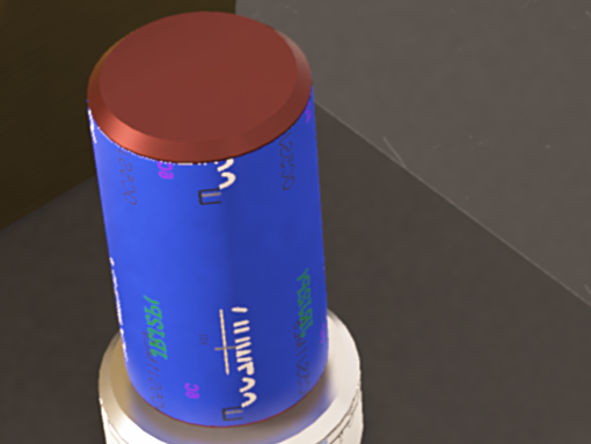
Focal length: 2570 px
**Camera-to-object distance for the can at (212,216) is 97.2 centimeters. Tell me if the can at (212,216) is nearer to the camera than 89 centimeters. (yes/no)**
no

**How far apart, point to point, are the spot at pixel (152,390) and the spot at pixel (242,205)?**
It comes to 12 centimeters.

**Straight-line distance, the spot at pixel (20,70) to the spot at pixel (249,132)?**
It comes to 22.5 centimeters.

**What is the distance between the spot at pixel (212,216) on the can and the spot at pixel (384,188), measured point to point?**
I get 26.6 centimeters.

